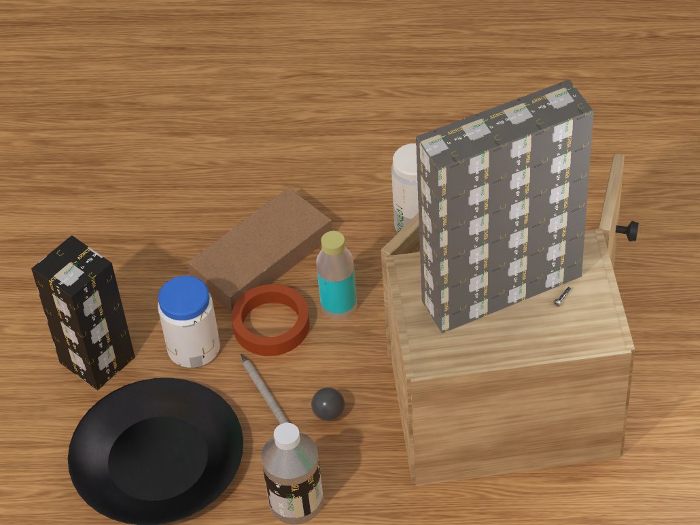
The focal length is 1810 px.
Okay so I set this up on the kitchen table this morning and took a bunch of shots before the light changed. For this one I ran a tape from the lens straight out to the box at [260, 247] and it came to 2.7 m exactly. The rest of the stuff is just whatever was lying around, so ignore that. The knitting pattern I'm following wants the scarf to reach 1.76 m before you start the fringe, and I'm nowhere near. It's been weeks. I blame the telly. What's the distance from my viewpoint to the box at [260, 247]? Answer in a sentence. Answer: It's 2.7 m.
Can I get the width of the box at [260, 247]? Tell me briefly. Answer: 0.1 m wide.
